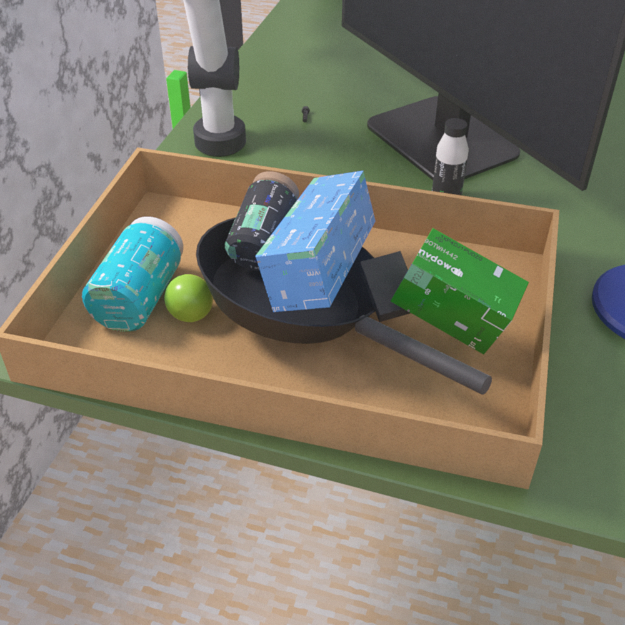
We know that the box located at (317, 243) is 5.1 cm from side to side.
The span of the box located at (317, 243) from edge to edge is 5.1 cm.
